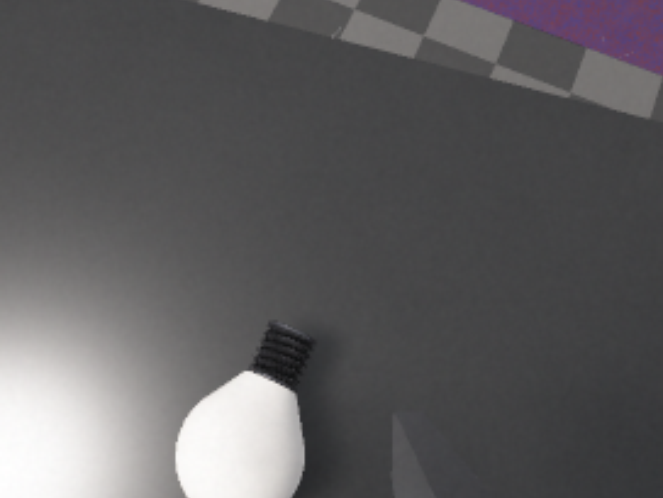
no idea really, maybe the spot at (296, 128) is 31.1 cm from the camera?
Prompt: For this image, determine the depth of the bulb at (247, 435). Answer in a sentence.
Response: Measured from the camera, the bulb at (247, 435) is 19.4 cm away.

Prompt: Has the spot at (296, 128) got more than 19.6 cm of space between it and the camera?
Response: yes

